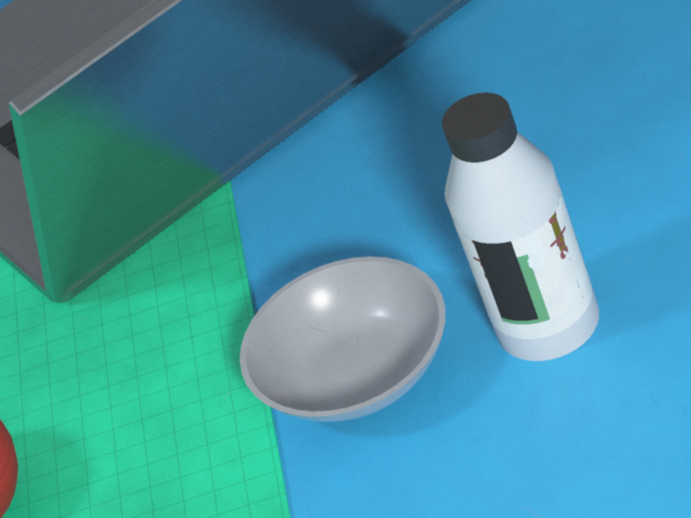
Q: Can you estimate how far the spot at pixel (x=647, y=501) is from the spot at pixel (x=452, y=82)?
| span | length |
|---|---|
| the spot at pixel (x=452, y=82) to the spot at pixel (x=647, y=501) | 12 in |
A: 12 in
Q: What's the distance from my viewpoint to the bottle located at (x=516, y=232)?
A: about 38 in
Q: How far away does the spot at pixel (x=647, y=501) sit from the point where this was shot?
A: about 38 in
